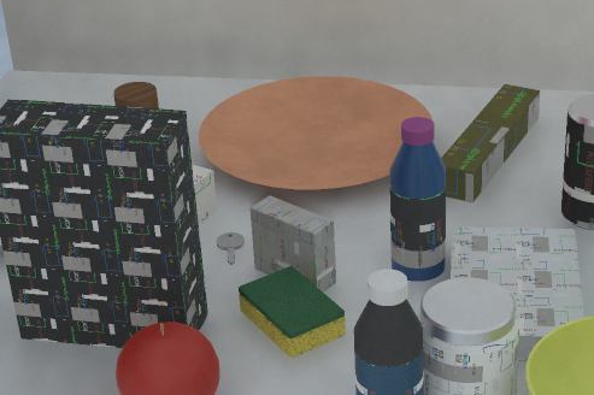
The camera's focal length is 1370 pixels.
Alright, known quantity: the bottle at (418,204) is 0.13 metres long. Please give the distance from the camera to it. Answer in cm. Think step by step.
True size = 13.0 cm, as given
Opposite edges: (418, 117), (418, 281)
Size in pixels = 281 − 117 = 164 px
Depth = focal length × true size / size in pixels = 1370 × 13.0 / 164 = 108.6 cm
